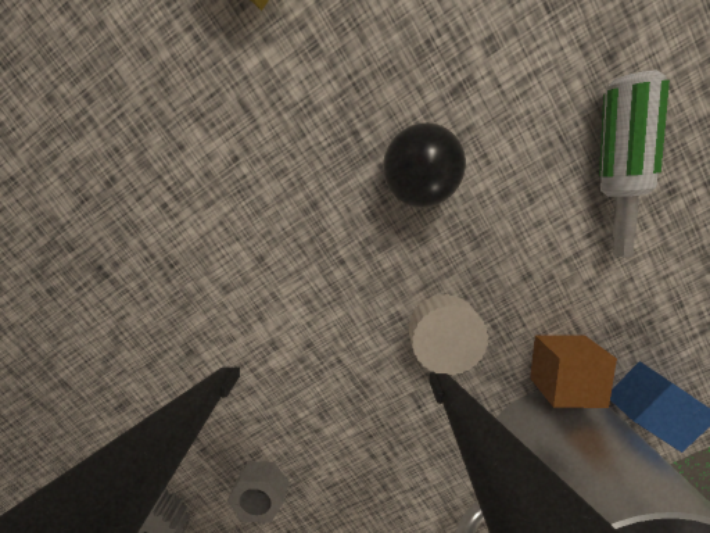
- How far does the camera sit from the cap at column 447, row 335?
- 198 mm
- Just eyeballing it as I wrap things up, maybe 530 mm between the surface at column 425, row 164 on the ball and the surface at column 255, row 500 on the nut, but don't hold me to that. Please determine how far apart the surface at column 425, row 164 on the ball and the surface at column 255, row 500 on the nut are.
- 242 mm
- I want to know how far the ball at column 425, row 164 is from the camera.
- 158 mm
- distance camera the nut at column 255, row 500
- 246 mm
